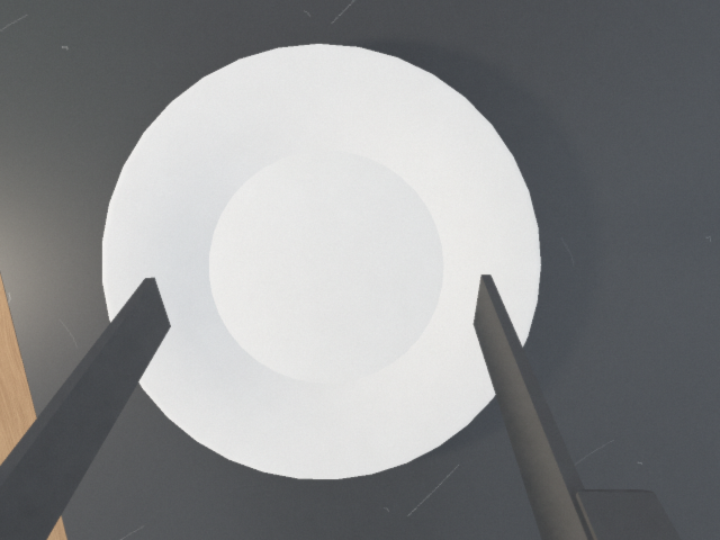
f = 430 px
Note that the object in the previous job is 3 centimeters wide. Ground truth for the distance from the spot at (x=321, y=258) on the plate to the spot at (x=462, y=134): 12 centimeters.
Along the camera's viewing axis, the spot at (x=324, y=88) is 26.6 centimeters out.
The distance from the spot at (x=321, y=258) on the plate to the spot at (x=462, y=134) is 12 centimeters.
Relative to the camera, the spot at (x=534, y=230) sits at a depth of 27.6 centimeters.
